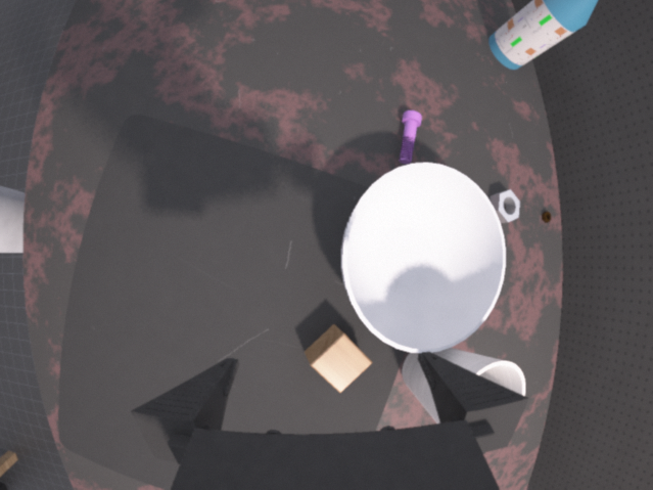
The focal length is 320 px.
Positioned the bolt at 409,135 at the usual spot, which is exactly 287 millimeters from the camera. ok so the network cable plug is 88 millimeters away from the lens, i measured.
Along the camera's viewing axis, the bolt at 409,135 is 287 millimeters out.
